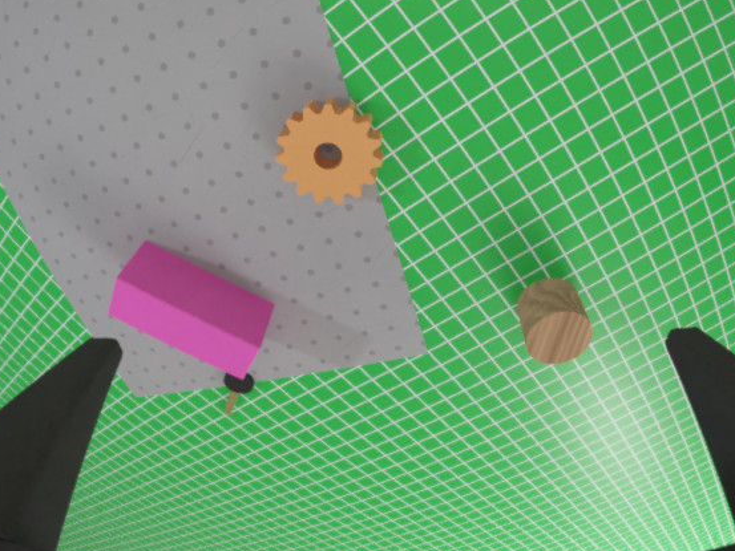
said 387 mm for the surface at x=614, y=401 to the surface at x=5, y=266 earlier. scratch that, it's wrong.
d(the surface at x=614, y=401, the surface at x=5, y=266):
476 mm.
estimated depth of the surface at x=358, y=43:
231 mm.
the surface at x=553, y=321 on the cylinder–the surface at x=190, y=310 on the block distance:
204 mm.
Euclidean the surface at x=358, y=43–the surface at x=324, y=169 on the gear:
65 mm.
